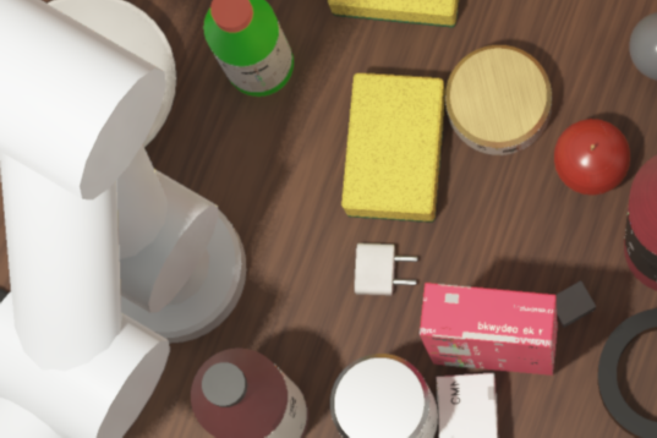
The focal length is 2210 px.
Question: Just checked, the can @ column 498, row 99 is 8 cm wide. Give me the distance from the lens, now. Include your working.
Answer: Physical span ~ 8.0 cm (your figure)
Edges: (445, 100), (551, 100)
Span in the image = 551 - 445 = 106 px
Distance from the camera = focal length * physical span / span in the image = 2210 * 8.0 / 106 = 166.8 cm
